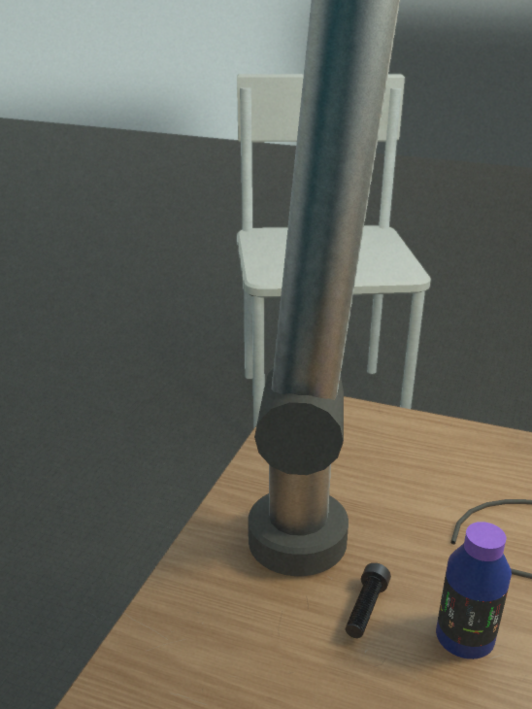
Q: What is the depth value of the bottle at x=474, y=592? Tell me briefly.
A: The camera is separated from the bottle at x=474, y=592 by 537 millimetres.
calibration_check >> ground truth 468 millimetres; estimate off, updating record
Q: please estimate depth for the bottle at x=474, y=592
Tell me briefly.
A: The bottle at x=474, y=592 has a depth from the camera of 468 millimetres.
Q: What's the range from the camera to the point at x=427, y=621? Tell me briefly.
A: Relative to the camera, the point at x=427, y=621 sits at a depth of 528 millimetres.
